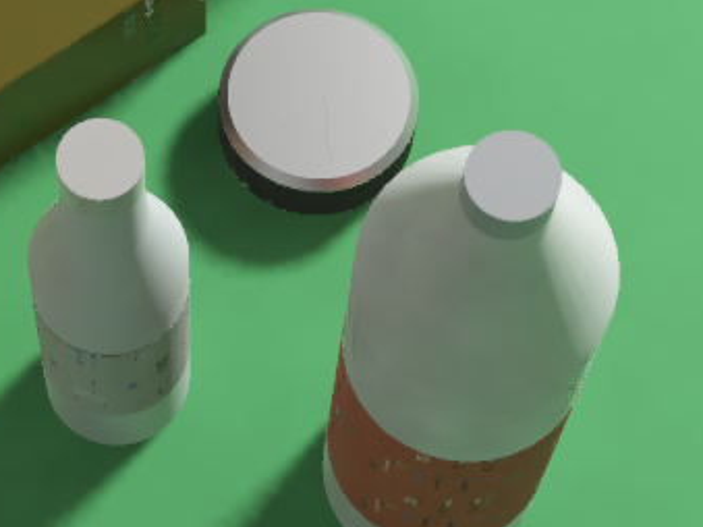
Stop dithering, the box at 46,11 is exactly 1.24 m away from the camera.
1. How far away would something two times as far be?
2.48 m
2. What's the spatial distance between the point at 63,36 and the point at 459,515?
0.289 m
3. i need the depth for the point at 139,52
1.297 m
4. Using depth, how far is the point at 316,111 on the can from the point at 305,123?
0.008 m
